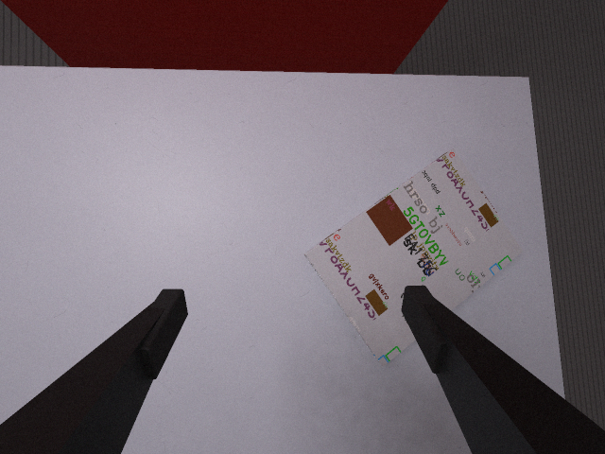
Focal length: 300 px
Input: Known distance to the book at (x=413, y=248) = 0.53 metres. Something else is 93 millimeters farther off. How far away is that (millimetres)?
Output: 623
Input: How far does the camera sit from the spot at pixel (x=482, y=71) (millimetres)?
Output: 1994
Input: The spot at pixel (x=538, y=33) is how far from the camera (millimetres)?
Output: 2075
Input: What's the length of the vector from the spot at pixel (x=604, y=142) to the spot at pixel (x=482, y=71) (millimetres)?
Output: 999
